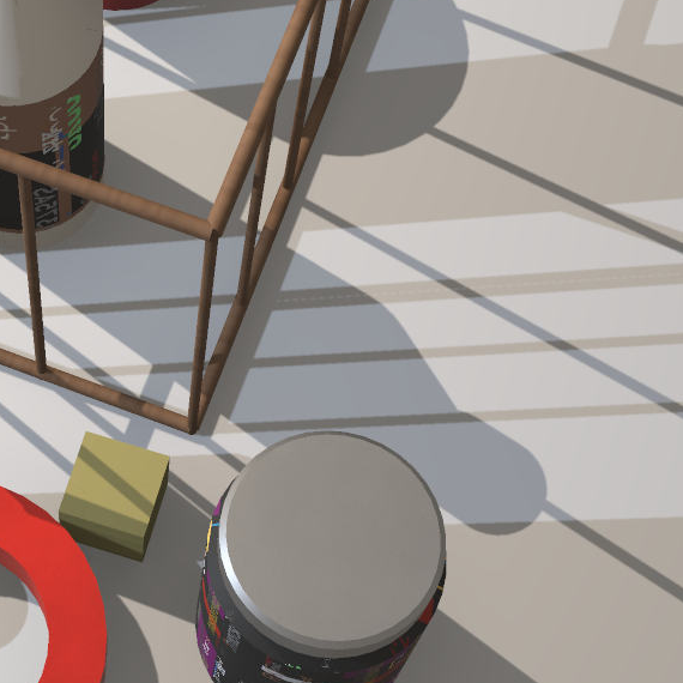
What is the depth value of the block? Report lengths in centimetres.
67.7 centimeters.

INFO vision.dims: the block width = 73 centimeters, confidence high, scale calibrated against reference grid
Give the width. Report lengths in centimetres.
It looks closer to 3.3 centimeters, so I'd double-check that 73 centimeters.

